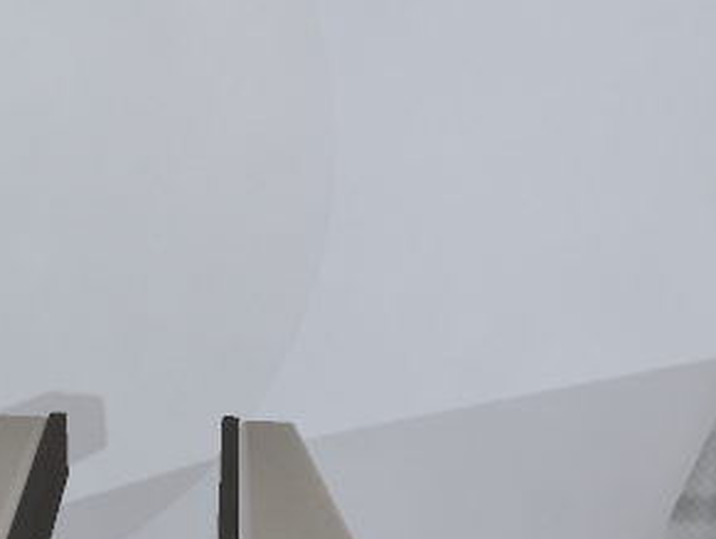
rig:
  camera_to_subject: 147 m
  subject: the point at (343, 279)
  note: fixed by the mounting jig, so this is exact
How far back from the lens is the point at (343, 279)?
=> I think there's been a mix-up: it looks like 147 mm, not 147 m.
